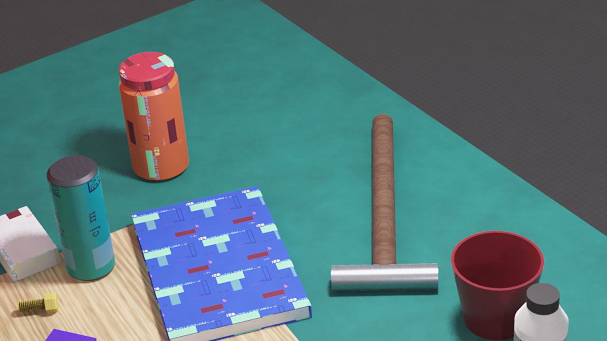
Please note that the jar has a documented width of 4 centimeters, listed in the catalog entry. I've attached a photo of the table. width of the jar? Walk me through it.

Actual size ≈ 4.0 cm (your figure)
So the width is 4.0 cm.
